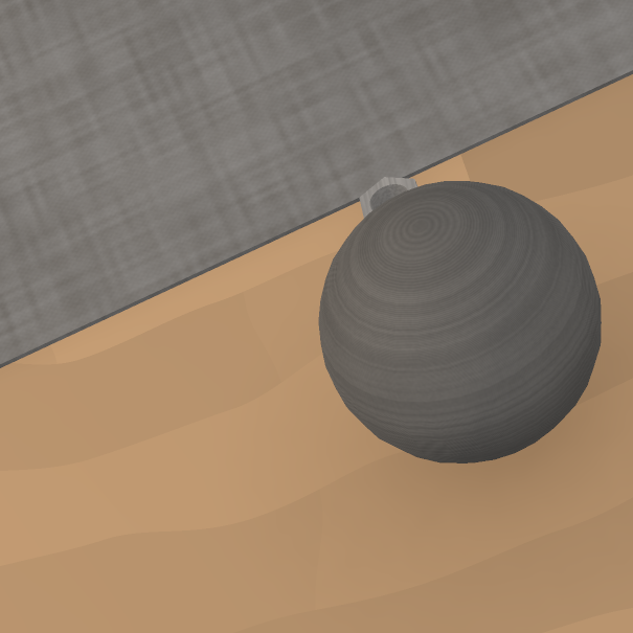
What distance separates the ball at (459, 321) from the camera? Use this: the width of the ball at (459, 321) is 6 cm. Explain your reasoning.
Physical span = 6.0 cm, as given
Edge pixels: (318, 322), (601, 322)
Span in the image = 601 − 318 = 283 px
Focal length ≈ 3750 px
Distance = focal length × physical span ÷ span in the image = 3750 × 6.0 ÷ 283 = 79.5 cm
